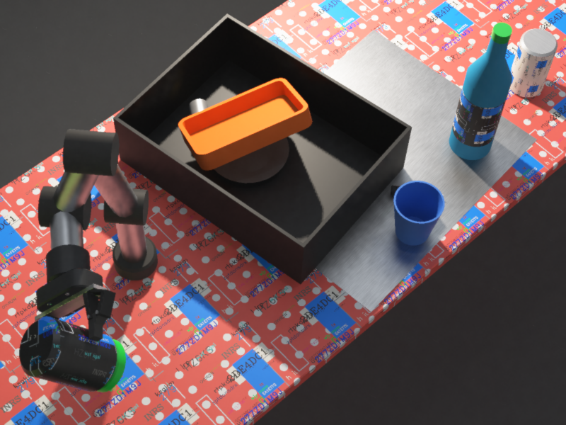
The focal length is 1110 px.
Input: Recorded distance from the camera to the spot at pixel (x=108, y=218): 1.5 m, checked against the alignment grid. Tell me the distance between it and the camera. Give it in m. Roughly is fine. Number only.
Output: 1.5
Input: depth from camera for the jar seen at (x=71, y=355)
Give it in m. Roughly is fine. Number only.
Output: 1.2
